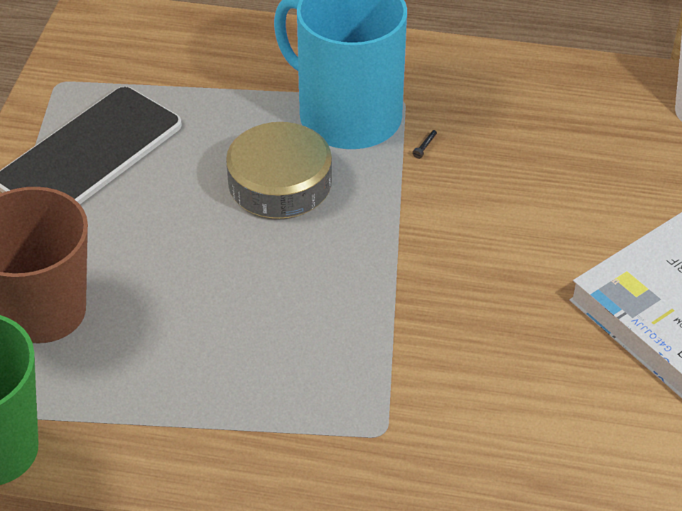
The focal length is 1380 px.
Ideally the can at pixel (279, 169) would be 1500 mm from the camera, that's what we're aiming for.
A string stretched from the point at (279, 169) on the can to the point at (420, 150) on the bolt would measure 129 mm.
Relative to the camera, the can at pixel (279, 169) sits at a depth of 1099 mm.
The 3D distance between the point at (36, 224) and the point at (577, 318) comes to 411 mm.
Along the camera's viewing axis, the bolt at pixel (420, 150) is 1154 mm out.
